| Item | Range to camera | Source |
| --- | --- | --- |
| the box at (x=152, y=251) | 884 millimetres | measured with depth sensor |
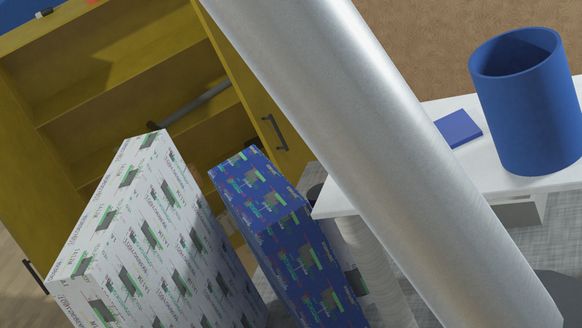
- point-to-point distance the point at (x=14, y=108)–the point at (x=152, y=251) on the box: 1694 millimetres
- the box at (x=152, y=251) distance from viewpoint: 884 millimetres
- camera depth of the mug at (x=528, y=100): 690 millimetres
